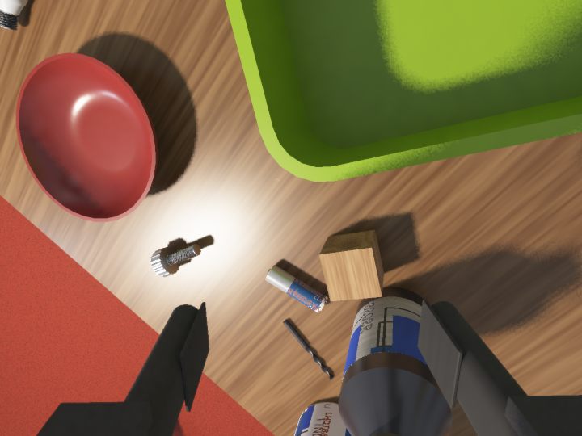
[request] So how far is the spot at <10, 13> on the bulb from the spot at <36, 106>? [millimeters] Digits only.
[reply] 70
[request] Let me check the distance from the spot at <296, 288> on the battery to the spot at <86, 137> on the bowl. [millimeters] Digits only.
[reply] 213
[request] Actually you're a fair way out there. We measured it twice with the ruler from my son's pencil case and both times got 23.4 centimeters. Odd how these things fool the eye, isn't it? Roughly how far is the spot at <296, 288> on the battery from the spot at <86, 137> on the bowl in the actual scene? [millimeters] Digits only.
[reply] 234
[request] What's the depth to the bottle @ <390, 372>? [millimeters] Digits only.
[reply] 212
